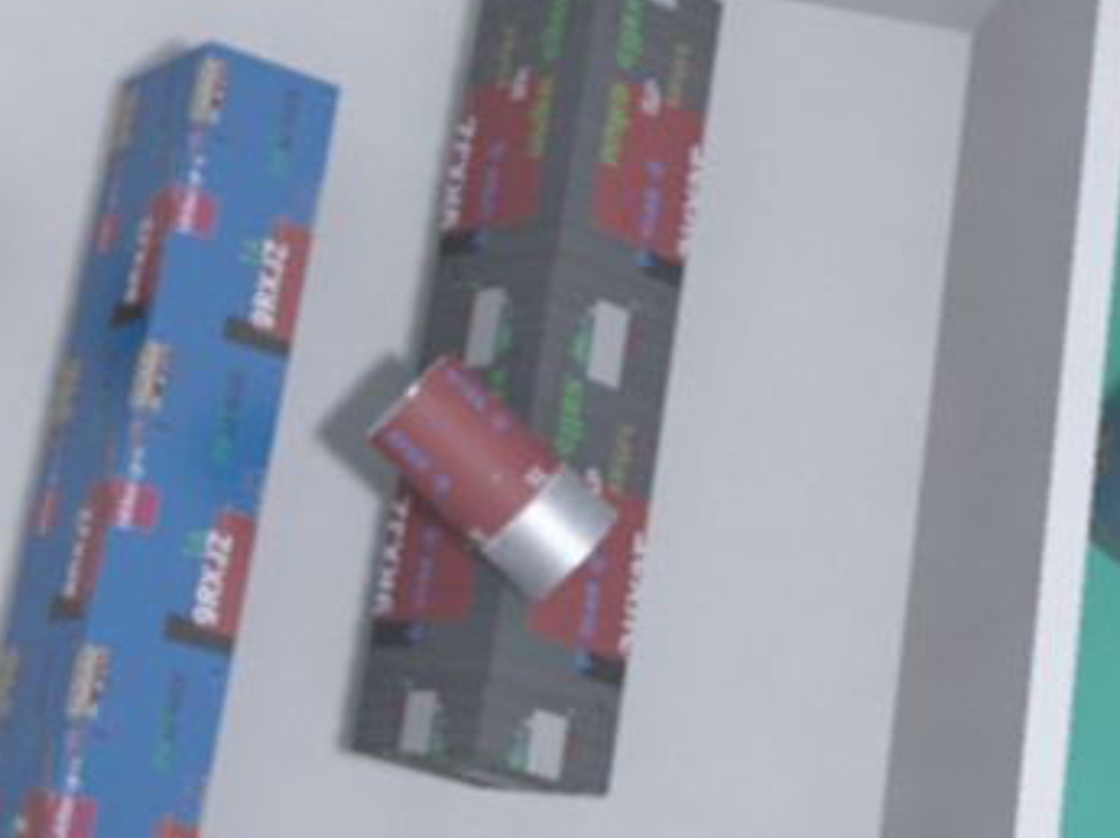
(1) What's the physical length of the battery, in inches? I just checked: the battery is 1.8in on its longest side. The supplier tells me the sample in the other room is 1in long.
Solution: 1.8
